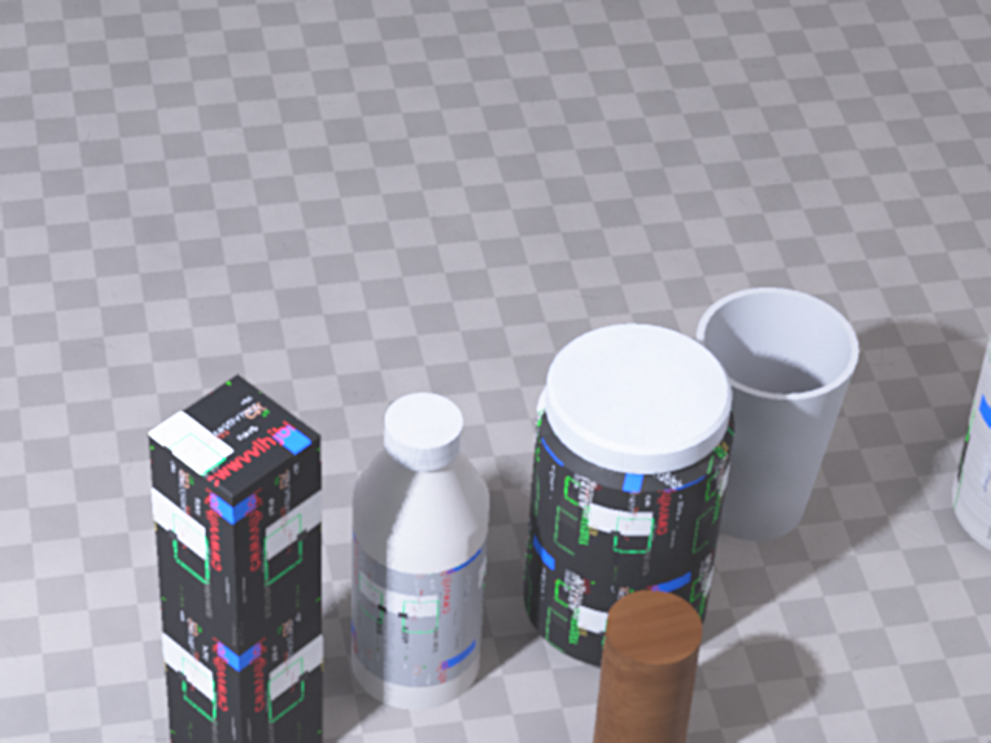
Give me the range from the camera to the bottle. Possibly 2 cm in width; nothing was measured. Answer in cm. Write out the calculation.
Physical size ≈ 5.4 cm
Opposite edges: (352, 548), (485, 554)
Apparent size = √((485 − 352)² + (554 − 548)²) = 133 px
Focal length ≈ 2580 px
Depth = focal length × physical size / apparent size = 2580 × 5.4 / 133 = 104.8 cm
